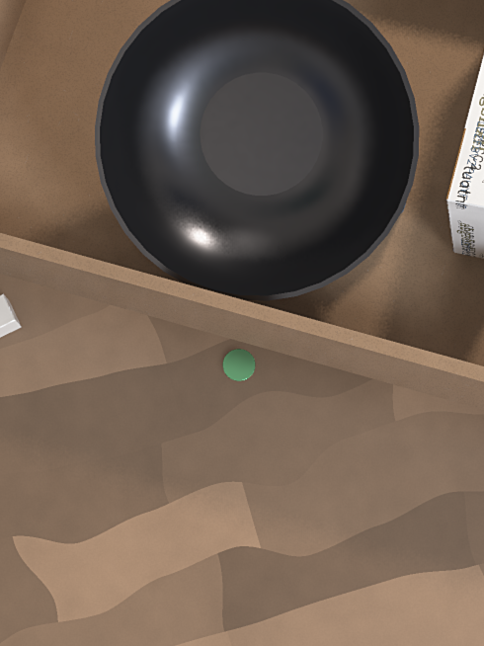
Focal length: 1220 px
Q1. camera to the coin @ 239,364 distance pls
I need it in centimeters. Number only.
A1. 77.1

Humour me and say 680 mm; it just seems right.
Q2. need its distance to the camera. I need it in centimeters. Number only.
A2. 77.1

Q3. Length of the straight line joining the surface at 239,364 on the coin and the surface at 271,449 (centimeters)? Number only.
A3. 5.7

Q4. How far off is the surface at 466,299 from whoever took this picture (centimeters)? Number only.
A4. 77.6

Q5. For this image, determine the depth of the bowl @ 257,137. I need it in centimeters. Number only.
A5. 75.1

